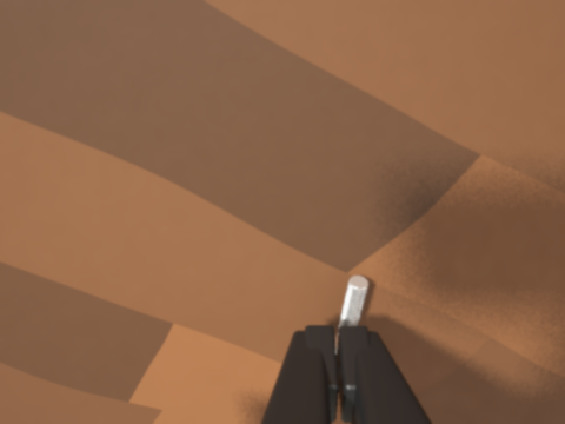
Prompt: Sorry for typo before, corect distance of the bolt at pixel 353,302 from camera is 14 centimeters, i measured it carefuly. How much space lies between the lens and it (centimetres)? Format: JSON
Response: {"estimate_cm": 14}

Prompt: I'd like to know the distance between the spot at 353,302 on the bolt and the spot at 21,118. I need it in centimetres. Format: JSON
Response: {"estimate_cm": 10}

